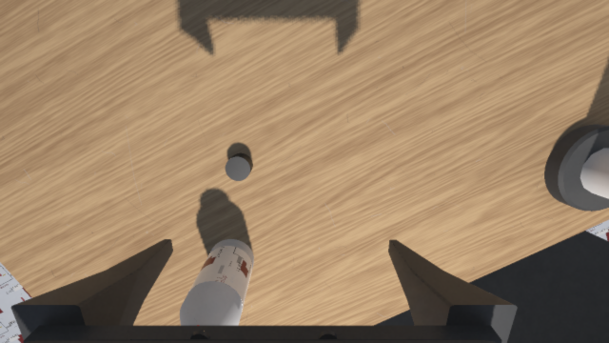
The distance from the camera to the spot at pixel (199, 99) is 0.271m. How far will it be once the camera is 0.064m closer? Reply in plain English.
Going by the figure you gave, it's 0.207m.
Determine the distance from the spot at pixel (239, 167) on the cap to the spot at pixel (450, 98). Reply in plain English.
Straight line: 0.21m.
